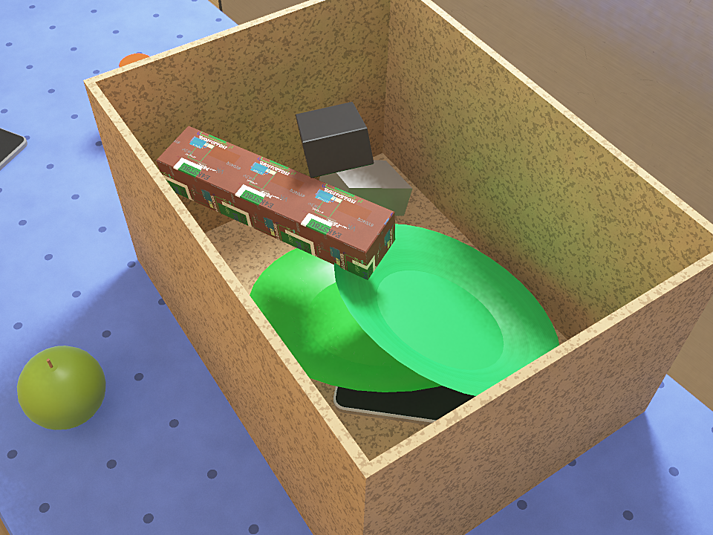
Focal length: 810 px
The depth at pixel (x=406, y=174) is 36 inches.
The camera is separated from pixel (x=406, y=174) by 36 inches.
